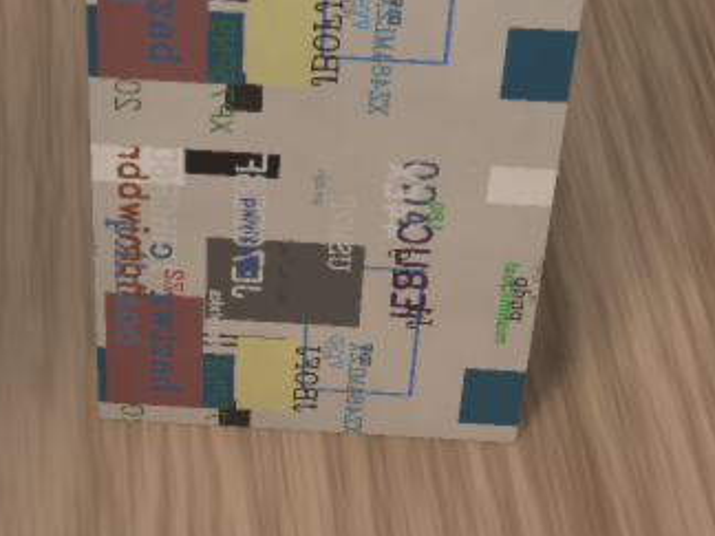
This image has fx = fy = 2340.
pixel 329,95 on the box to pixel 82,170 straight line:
155 mm
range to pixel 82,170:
637 mm
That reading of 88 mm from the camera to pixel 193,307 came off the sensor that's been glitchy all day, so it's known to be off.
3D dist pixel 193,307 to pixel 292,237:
33 mm
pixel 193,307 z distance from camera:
543 mm
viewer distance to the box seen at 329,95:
498 mm
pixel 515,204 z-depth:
518 mm
